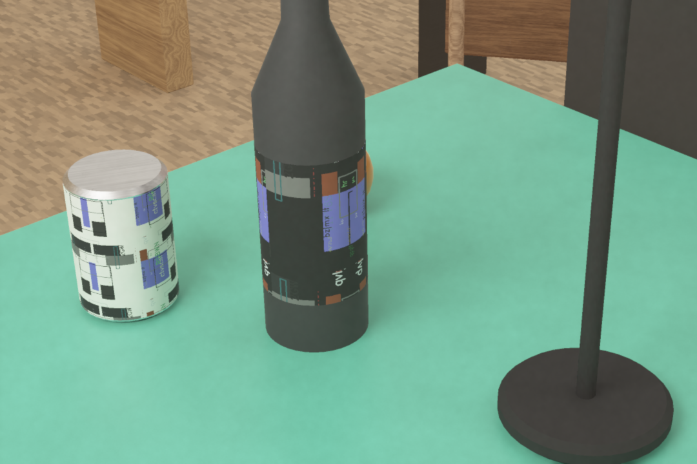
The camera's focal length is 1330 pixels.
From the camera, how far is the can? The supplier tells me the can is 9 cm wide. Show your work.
True span = 9.0 cm, as given
Edge pixels: (72, 243), (173, 229)
Span in pixels = √((173 - 72)² + (243 - 229)²) = 102 px
Distance = focal length × true span / span in pixels = 1330 × 9.0 / 102 = 117.4 cm
